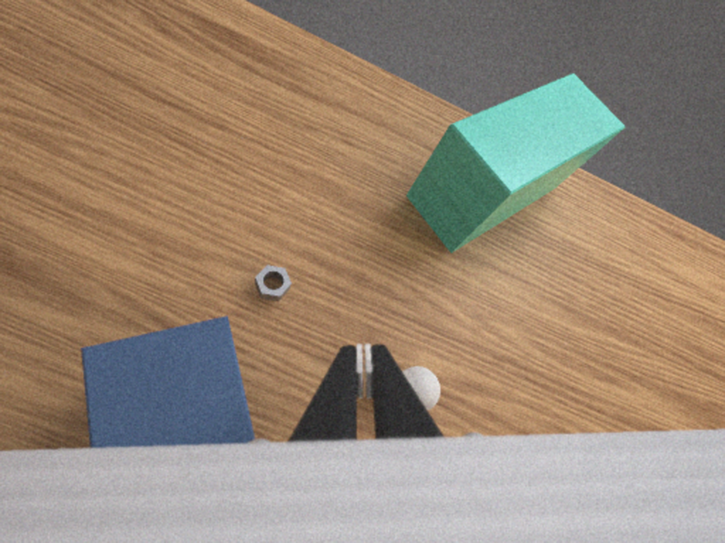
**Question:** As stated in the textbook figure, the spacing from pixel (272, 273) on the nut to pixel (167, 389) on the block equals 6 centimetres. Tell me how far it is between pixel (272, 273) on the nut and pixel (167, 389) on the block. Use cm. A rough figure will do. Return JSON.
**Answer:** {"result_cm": 6}

